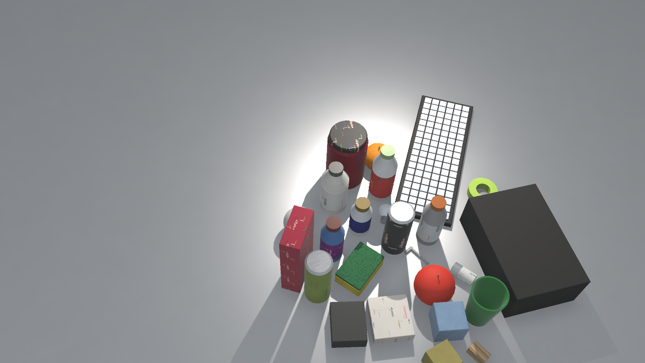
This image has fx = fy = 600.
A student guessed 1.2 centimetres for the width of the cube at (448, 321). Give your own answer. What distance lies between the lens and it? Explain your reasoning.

Physical size ≈ 6.9 cm
Edges: (430, 322), (466, 320)
Size in pixels = sqrt((466 - 430)^2 + (322 - 320)^2) = 36 px
Depth = focal length * physical size / size in pixels = 600 * 6.9 / 36 = 115.0 cm
